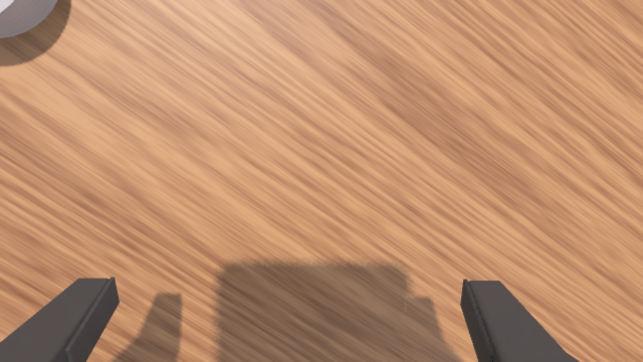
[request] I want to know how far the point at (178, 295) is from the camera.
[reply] About 7.1 inches.
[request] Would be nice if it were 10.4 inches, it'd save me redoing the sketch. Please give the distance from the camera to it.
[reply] About 7.1 inches.
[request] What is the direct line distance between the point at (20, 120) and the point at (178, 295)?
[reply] About 2.8 inches.
